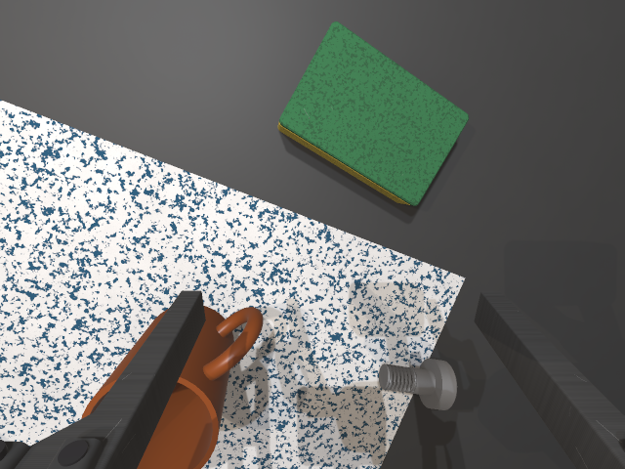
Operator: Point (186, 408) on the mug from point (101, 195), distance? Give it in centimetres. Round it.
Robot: approximately 16 cm
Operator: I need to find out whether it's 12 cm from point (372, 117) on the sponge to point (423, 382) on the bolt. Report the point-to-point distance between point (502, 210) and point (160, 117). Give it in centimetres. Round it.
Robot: approximately 28 cm
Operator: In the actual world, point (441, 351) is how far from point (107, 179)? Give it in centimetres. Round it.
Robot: approximately 30 cm
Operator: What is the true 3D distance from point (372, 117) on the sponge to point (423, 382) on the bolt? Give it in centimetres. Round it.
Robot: approximately 20 cm
